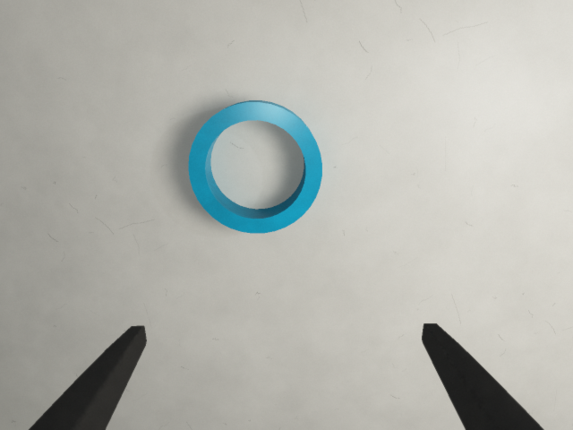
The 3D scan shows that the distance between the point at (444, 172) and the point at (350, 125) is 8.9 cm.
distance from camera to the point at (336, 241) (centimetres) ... 33.7
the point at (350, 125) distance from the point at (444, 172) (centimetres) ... 8.9
